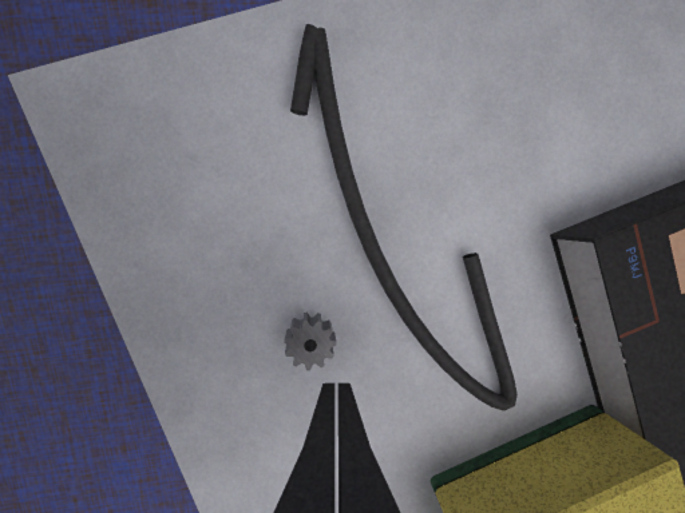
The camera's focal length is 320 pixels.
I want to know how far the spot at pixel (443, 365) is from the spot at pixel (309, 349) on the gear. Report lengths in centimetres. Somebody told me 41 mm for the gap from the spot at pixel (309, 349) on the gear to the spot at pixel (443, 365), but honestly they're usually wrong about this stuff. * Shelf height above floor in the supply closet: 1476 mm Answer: roughly 6.1 cm
